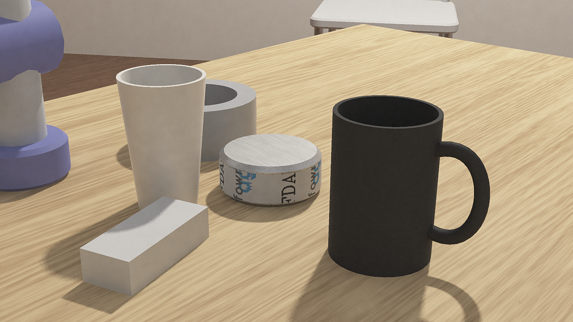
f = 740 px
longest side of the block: 0.099 m
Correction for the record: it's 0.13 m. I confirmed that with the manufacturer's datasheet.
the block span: 0.13 m
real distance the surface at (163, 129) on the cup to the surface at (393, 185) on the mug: 0.232 m
